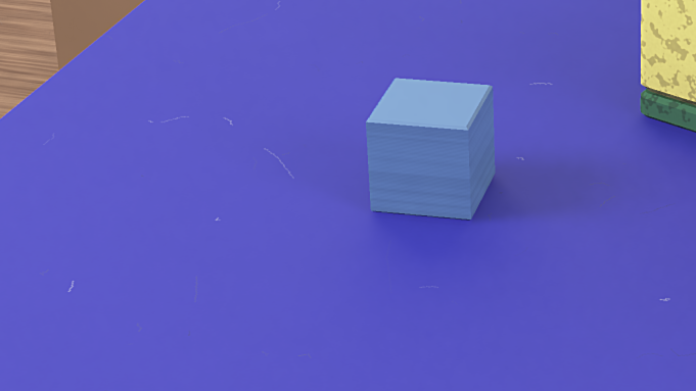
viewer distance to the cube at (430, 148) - 44.7cm
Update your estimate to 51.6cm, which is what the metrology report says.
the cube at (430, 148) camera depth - 51.6cm
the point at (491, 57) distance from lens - 60.7cm
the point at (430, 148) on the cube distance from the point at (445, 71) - 8.8cm
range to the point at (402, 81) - 53.6cm
